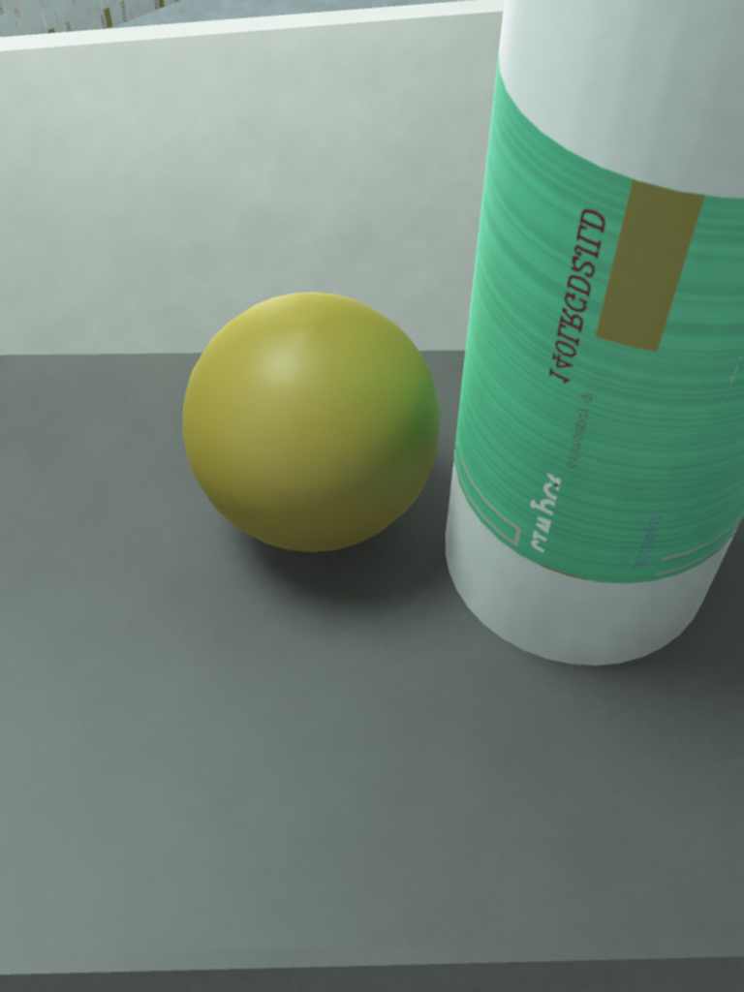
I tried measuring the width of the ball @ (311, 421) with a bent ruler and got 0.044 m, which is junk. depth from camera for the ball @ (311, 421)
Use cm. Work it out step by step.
True size ~ 6.7 cm
Edge pixels: (199, 358), (423, 485)
Size in the image = sqrt((423 - 199)**2 + (485 - 358)**2) = 257 px
Focal length ~ 1060 px
Depth = focal length * true size / size in the image = 1060 * 6.7 / 257 = 27.6 cm
